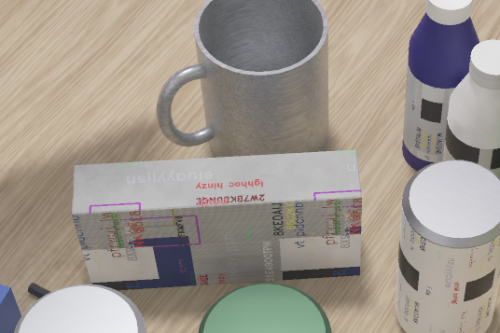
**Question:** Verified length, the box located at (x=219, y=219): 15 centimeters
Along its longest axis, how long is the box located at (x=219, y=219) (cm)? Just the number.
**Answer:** 15

